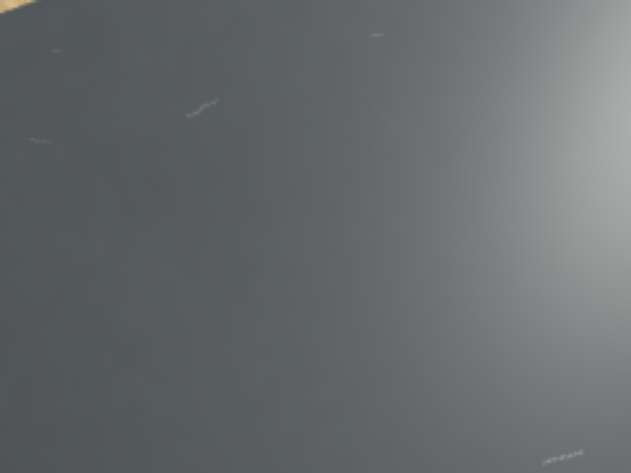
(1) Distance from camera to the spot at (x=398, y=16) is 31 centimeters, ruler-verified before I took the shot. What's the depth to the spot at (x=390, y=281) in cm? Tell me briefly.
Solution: 20.9 centimeters from the camera.
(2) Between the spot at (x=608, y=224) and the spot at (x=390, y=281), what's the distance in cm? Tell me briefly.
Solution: Straight line: 7.4 centimeters.
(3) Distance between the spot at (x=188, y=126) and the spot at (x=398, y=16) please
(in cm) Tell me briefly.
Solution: 10.5 centimeters
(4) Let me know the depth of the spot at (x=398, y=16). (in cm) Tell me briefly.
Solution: From what you told me, 31 centimeters.
